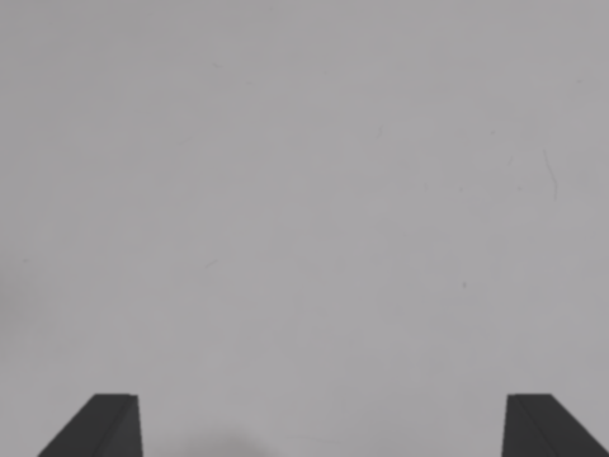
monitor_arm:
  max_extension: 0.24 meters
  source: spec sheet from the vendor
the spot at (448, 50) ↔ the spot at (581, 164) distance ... 0.15 meters
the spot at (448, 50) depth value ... 0.39 meters
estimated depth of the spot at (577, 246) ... 0.25 meters
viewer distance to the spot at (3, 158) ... 0.39 meters
